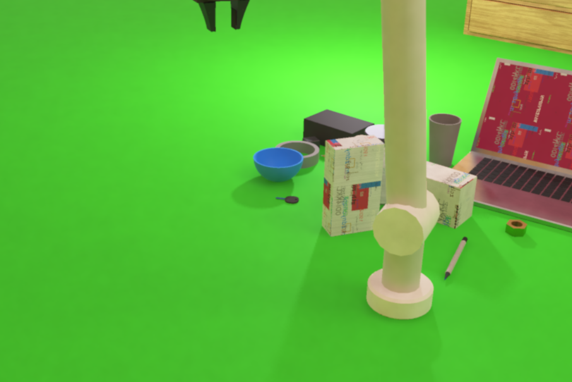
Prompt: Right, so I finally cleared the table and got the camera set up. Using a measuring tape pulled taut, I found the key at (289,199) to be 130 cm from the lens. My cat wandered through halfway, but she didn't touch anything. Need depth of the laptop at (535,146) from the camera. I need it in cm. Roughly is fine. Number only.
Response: 143

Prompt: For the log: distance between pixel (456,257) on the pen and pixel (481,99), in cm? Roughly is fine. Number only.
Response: 75

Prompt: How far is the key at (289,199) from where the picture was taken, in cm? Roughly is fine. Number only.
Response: 130

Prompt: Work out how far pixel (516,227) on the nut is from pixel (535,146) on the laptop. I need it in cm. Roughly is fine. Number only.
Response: 29

